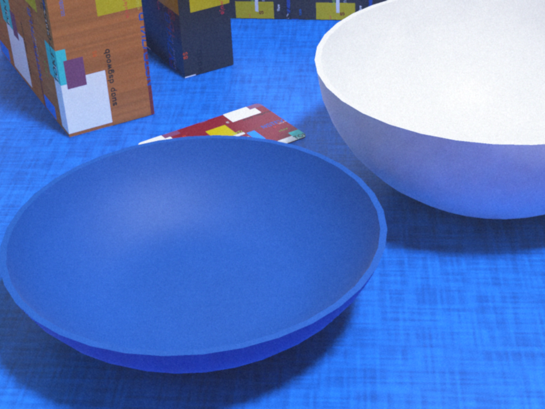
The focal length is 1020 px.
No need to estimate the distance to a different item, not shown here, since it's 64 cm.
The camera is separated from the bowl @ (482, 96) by 60 cm.
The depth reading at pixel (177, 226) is 52 cm.
